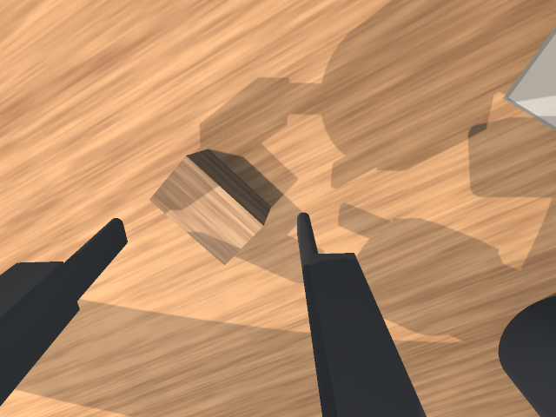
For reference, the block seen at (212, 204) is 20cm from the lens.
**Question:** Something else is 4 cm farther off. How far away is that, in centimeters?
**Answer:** 24 cm

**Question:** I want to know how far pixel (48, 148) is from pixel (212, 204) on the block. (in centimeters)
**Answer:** approx. 15.4 cm

